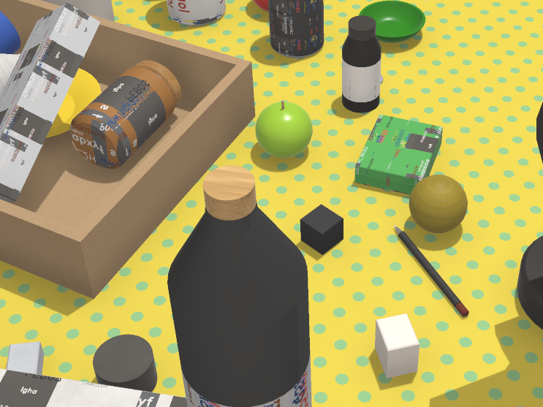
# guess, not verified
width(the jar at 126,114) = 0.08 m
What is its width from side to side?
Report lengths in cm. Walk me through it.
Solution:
Distance: about 104.1 cm
Edge pixels: (104, 91), (149, 136)
Size in the image = sqrt((149 - 104)^2 + (136 - 91)^2) = 64 px
Focal length: about 1000 px
Real size = distance * size in the image / focal length = 104.1 * 64 / 1000 = 6.7 cm
